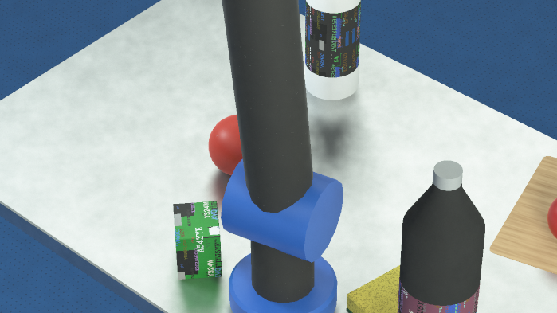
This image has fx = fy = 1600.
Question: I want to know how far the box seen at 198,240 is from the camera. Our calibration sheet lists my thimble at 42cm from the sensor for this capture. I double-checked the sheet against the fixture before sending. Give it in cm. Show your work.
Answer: Physical size: about 9.3 cm
Endpoints: (195, 202), (200, 277)
Apparent size = sqrt((200 - 195)^2 + (277 - 202)^2) = 75 px
Depth = focal length * physical size / apparent size = 1600 * 9.3 / 75 = 198.4 cm
